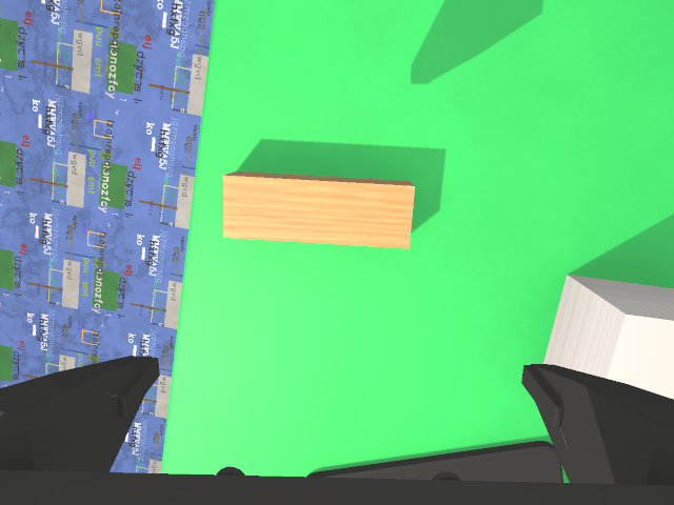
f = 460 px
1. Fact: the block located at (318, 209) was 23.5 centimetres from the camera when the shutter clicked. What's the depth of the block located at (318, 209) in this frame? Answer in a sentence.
The block located at (318, 209) has a depth from the camera of 23.5 centimetres.
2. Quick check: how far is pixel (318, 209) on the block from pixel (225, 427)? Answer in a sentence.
Between pixel (318, 209) on the block and pixel (225, 427), the distance is 16.3 centimetres.
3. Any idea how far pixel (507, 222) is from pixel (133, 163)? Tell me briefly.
Pixel (507, 222) and pixel (133, 163) are 120.3 centimetres apart.
